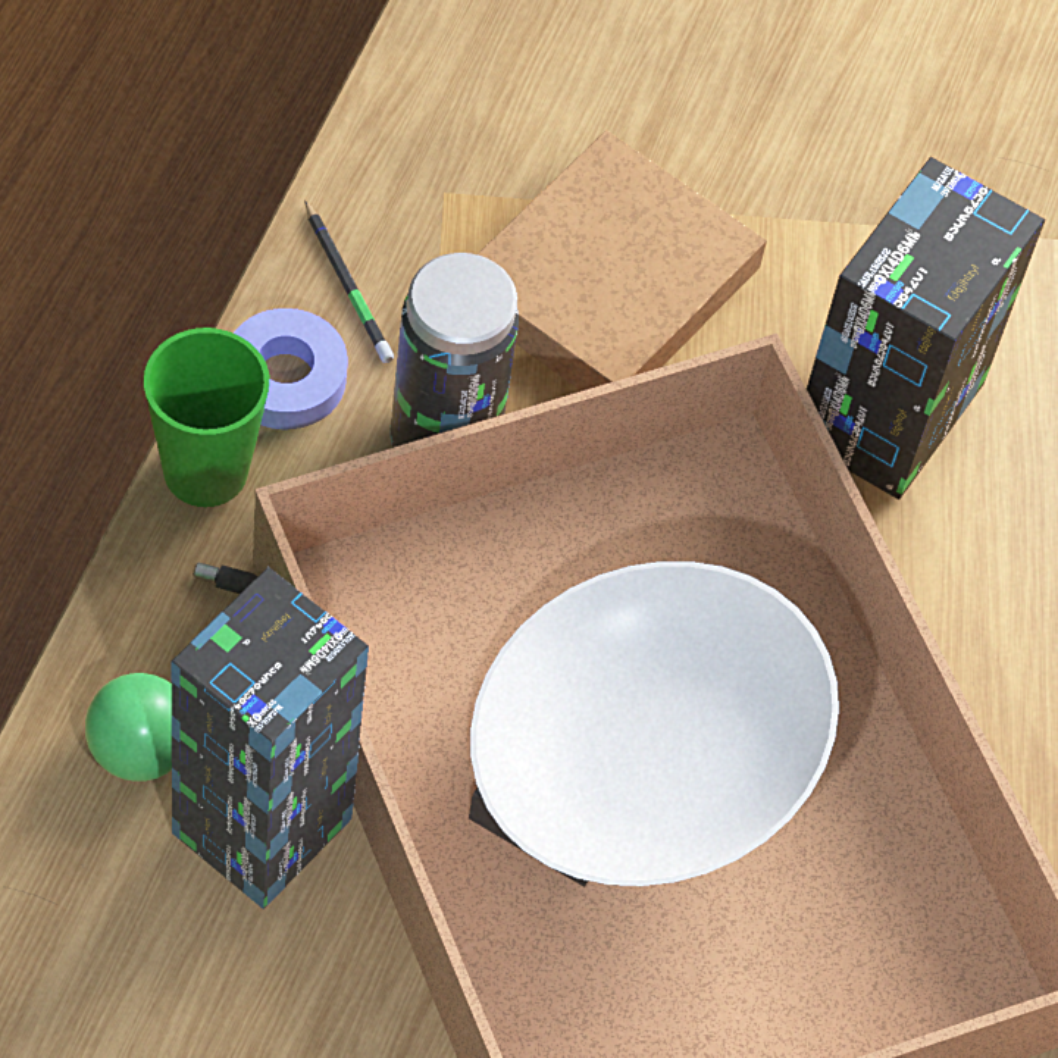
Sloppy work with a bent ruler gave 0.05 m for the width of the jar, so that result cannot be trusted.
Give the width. Approximately 0.06 m
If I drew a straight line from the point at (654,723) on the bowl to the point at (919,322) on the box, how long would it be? Approximately 0.25 m
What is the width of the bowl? Approximately 0.19 m
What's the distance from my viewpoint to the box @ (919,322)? Approximately 1.79 m
